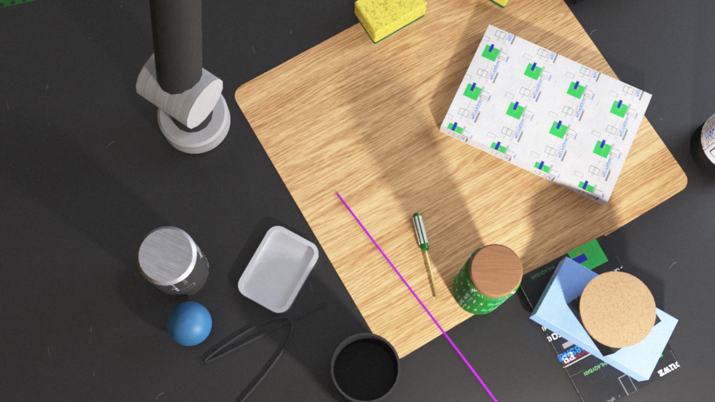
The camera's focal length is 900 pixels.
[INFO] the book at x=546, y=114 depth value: 124.4 centimeters
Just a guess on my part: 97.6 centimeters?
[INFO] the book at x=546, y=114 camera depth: 124.4 centimeters
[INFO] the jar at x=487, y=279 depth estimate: 105.2 centimeters
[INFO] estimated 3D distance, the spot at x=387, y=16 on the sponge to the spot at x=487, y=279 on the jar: 42.1 centimeters
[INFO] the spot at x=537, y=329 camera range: 119.2 centimeters
